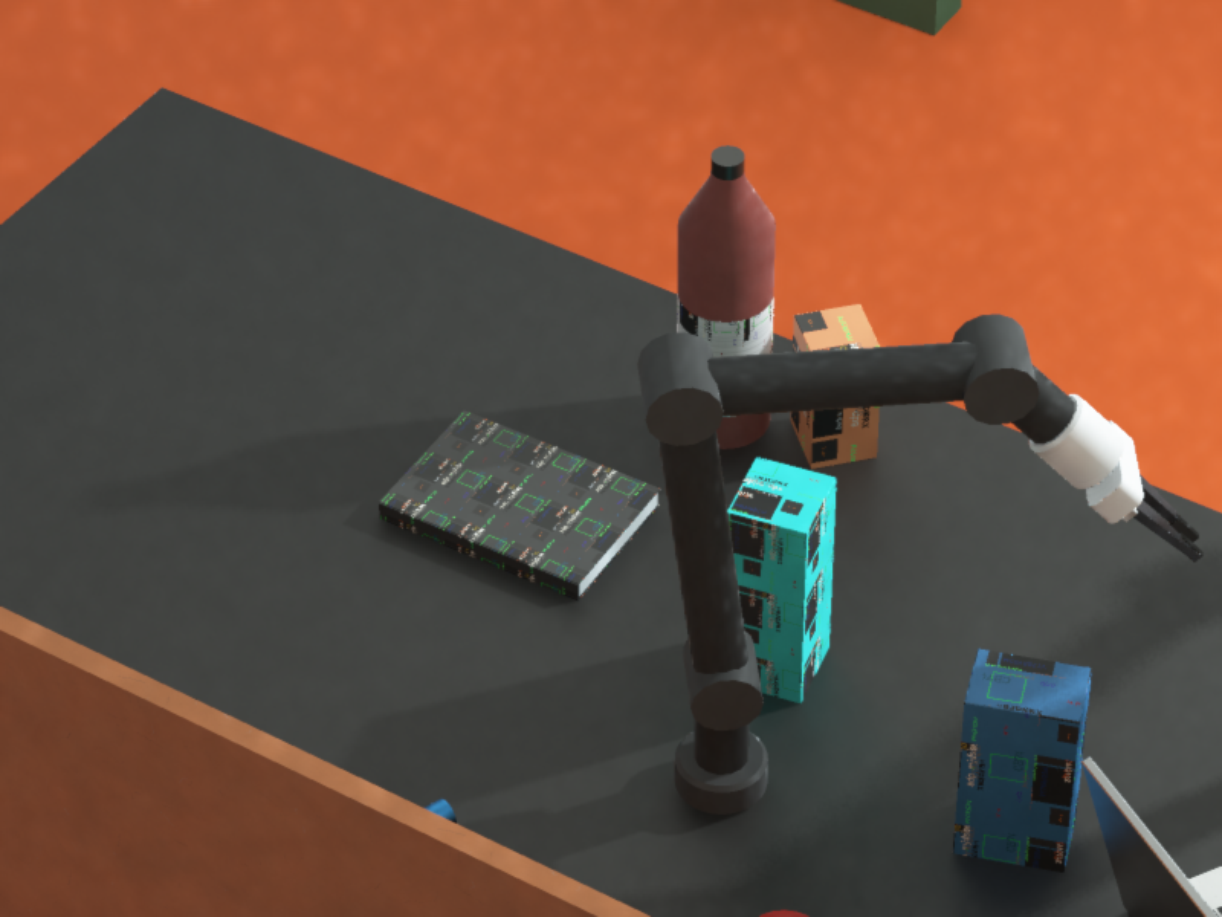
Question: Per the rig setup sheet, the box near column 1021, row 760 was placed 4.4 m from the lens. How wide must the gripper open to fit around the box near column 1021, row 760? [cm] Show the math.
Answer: Depth = 440.0 cm (your figure)
Edge pixels: (962, 754), (1080, 767)
Apparent size = sqrt((1080 - 962)^2 + (767 - 754)^2) = 119 px
Focal length: about 3950 px
True size = depth * apparent size / focal length = 440.0 * 119 / 3950 = 13.3 cm
